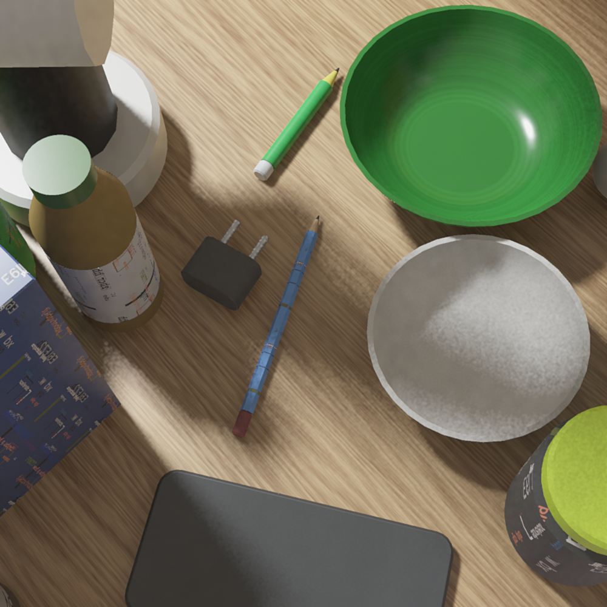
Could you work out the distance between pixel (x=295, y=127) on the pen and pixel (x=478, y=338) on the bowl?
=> 16.7 centimetres
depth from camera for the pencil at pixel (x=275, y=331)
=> 53.4 centimetres
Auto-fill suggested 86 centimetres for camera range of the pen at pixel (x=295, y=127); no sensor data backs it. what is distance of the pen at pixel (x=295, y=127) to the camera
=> 58.1 centimetres
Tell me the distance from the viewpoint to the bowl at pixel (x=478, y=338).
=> 53.2 centimetres
